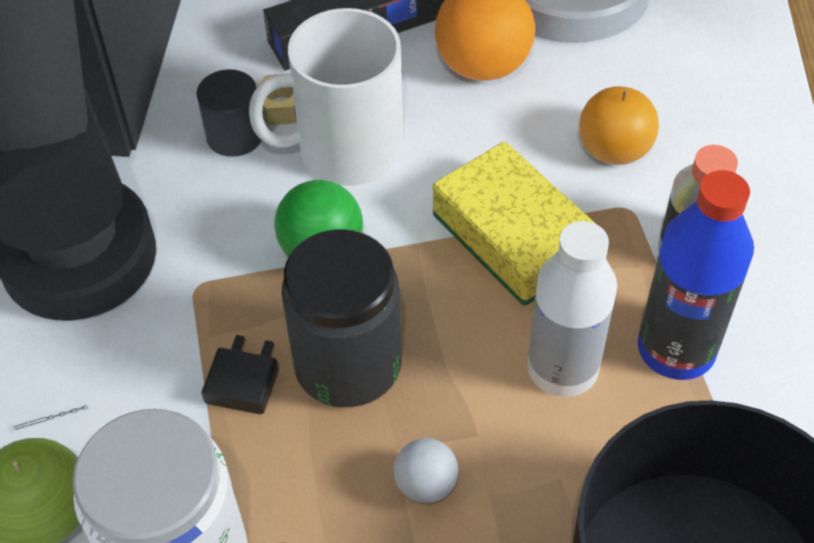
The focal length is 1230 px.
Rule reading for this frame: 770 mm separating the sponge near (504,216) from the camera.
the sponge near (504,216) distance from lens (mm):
770
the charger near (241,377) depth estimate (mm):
724
